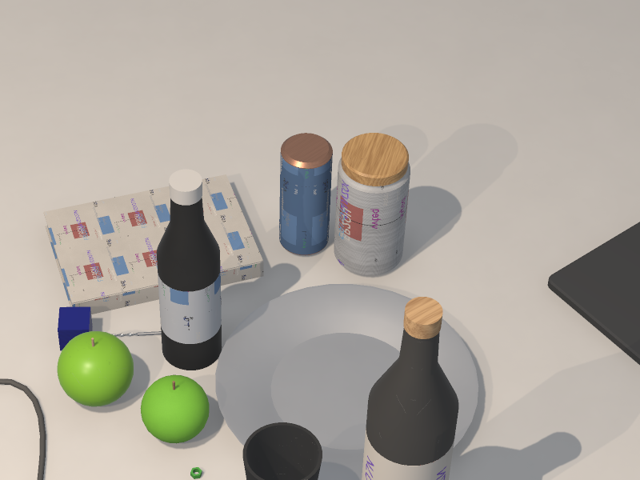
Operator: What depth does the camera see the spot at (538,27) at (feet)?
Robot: The camera is 6.7 feet from the spot at (538,27).
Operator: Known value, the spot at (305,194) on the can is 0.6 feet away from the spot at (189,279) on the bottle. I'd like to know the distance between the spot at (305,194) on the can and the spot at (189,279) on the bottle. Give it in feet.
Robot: 0.6 feet, as you mentioned.
